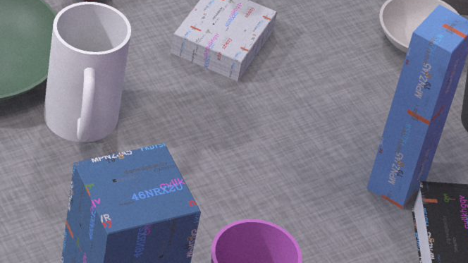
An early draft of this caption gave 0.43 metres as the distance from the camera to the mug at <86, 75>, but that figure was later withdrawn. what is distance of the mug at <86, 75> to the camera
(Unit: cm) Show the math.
Real size ≈ 12.7 cm
Opposite edges: (75, 141), (95, 2)
Apparent size = √((95 − 75)² + (141 − 2)²) = 140 px
Focal length ≈ 1670 px
Distance = focal length × real size / apparent size = 1670 × 12.7 / 140 = 151.5 cm
